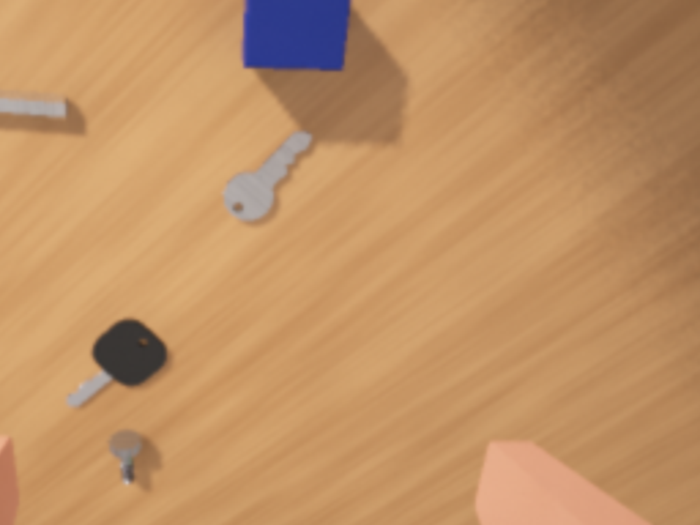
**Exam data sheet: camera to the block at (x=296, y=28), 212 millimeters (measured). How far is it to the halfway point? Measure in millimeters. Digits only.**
106

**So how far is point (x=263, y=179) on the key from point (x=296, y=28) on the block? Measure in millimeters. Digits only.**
61

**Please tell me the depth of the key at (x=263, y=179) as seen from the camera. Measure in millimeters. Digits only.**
255

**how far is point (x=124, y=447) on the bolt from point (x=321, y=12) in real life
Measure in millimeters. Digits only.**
191

